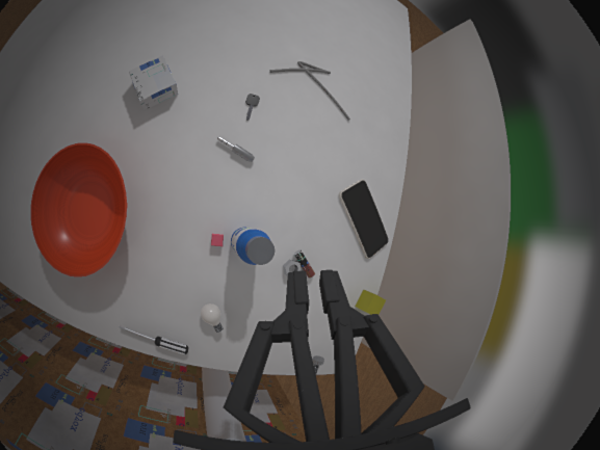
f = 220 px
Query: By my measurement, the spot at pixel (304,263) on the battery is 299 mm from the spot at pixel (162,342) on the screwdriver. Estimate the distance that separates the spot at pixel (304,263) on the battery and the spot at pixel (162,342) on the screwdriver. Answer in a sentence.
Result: The Euclidean distance from the spot at pixel (304,263) on the battery to the spot at pixel (162,342) on the screwdriver measures 299 mm.
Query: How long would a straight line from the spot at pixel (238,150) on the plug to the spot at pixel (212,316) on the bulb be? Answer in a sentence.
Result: Between the spot at pixel (238,150) on the plug and the spot at pixel (212,316) on the bulb, the distance is 280 mm.
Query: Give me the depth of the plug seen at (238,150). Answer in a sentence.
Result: Seen from the camera, the plug seen at (238,150) lies at a depth of 354 mm.
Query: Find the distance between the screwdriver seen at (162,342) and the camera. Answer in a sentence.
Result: Along the camera's viewing axis, the screwdriver seen at (162,342) is 301 mm out.
